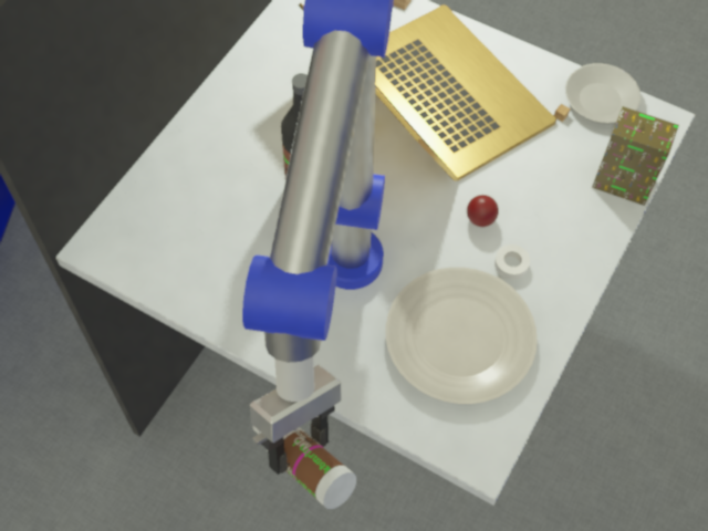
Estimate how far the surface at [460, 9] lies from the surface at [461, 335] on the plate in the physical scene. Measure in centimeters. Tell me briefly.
Straight line: 182.6 cm.

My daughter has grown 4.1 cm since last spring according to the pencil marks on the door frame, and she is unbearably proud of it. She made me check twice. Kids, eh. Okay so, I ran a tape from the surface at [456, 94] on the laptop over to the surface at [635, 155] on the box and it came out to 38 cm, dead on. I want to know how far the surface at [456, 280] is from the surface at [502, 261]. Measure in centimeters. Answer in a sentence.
It comes to 8.9 cm.

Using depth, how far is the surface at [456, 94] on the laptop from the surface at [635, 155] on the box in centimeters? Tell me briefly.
38 cm

